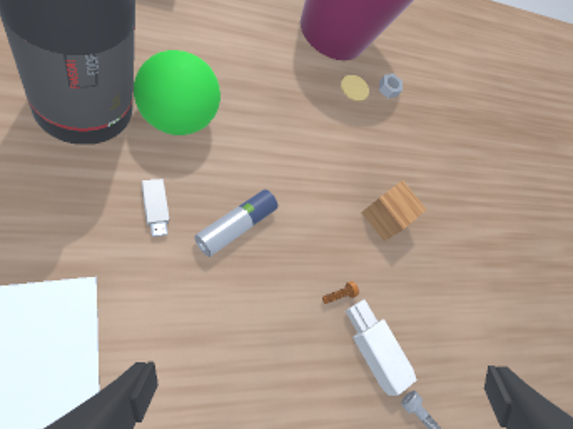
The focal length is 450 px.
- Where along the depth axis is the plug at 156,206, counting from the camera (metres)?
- 0.249 m
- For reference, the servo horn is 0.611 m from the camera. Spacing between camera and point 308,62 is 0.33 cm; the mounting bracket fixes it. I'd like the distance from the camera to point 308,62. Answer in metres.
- That 0.33 cm doesn't fit this picture. I'd estimate 0.329 m.
